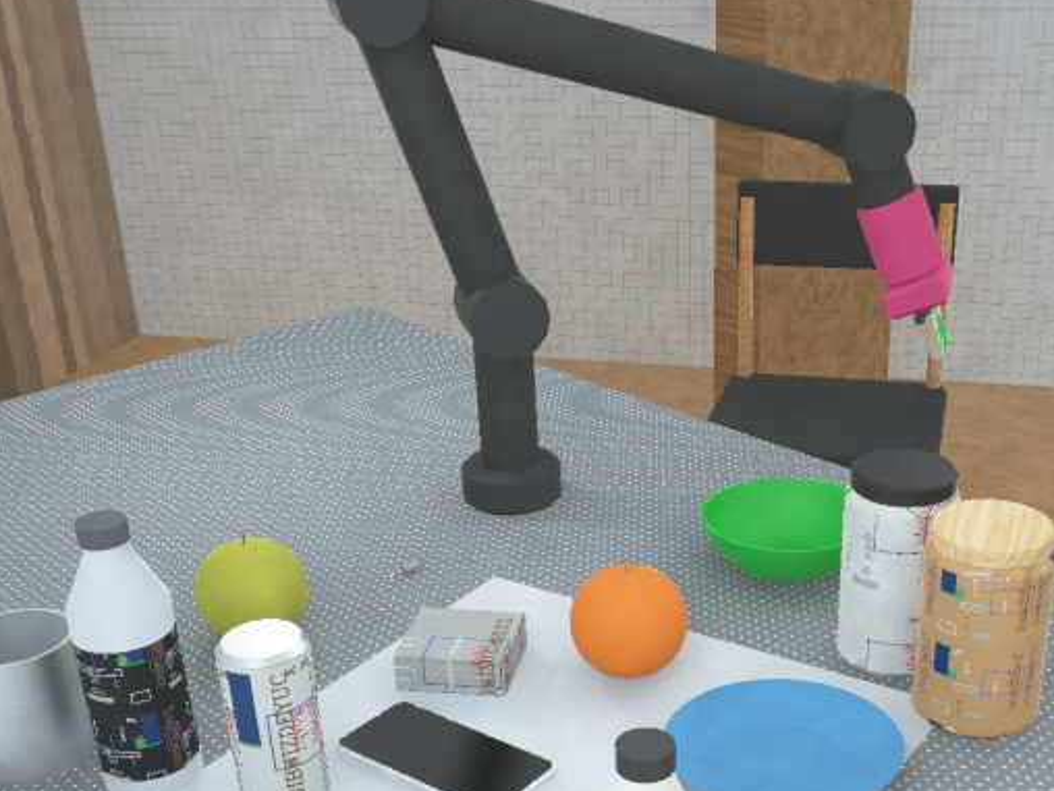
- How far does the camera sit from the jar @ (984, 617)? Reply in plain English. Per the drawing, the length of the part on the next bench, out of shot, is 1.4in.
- 35.7in.
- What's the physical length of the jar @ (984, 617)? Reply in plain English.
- It's 6.1in long.
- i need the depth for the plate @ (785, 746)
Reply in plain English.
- Its depth is about 37.2in.
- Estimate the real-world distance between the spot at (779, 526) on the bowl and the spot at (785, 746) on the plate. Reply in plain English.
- ~12.7in
